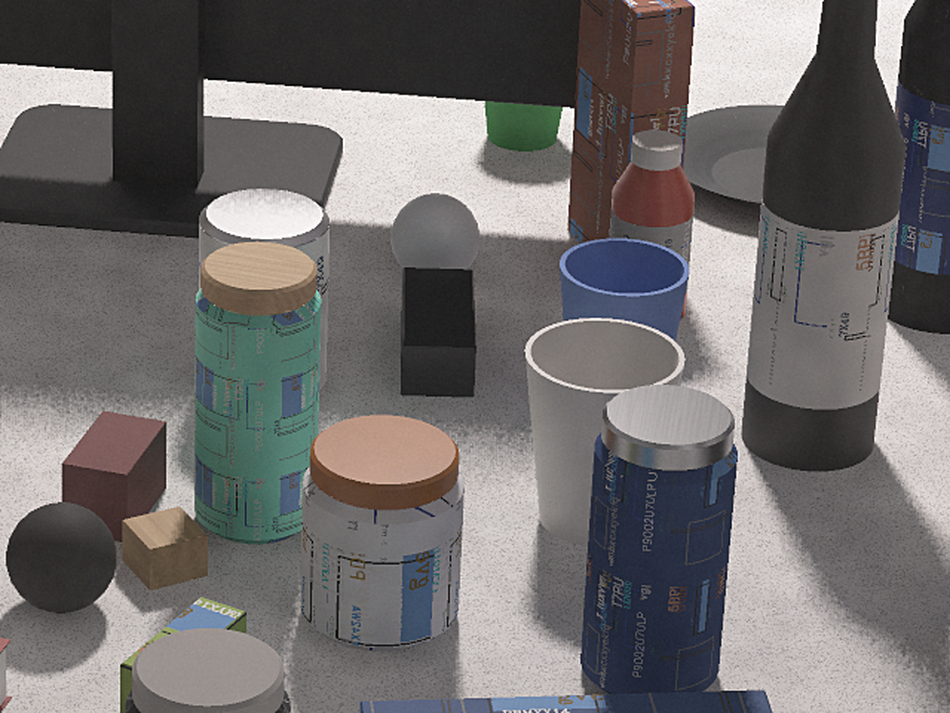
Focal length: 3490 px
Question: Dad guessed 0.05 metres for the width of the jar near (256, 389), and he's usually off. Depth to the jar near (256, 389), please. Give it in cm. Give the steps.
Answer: Physical size ≈ 6.5 cm
Endpoints: (195, 391), (319, 394)
Size in pixels = √((319 - 195)² + (394 - 391)²) = 124 px
Depth = focal length · physical size / size in pixels = 3490 · 6.5 / 124 = 182.9 cm
